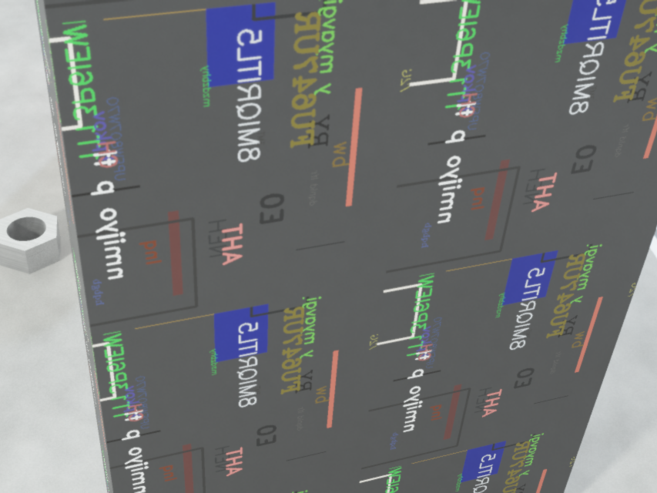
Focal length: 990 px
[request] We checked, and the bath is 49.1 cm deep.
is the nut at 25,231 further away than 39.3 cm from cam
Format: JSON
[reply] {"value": true}
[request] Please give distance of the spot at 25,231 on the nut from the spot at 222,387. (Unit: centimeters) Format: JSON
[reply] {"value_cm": 28.2}
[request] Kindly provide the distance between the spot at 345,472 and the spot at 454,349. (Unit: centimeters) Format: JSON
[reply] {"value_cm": 6.6}
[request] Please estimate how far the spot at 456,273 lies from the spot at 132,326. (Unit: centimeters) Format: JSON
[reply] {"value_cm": 10.2}
